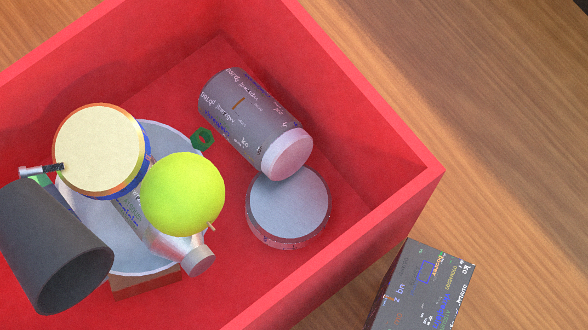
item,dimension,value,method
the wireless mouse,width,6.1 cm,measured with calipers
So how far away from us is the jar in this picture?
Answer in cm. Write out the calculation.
Real size ~ 6.1 cm
Endpoints: (233, 146), (276, 100)
Apparent size = sqrt((276 - 233)**2 + (146 - 100)**2) = 63 px
Focal length ~ 1240 px
Depth = focal length * real size / apparent size = 1240 * 6.1 / 63 = 120.1 cm
